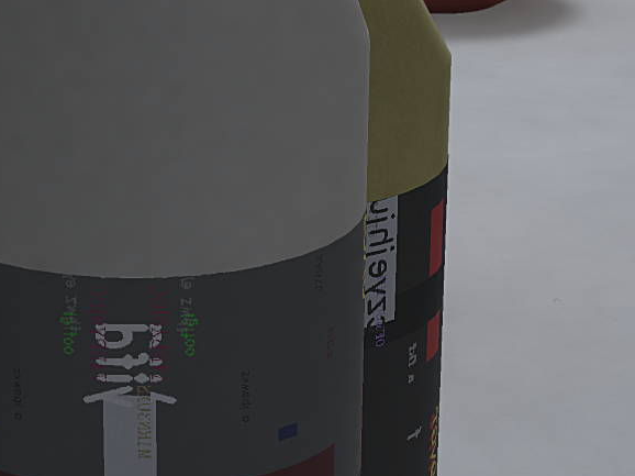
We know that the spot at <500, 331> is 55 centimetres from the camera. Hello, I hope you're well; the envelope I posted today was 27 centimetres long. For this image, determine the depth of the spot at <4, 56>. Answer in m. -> 0.257
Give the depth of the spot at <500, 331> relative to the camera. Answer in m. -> 0.55
